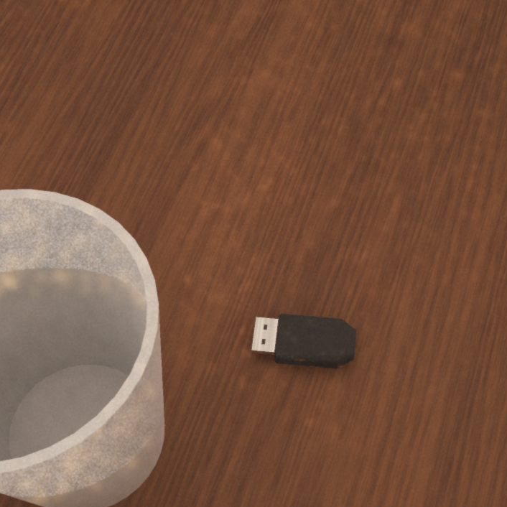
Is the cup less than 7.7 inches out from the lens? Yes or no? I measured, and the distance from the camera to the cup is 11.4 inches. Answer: no
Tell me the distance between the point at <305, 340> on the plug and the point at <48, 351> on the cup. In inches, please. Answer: roughly 3.7 inches
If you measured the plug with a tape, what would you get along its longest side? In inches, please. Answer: roughly 1.5 inches
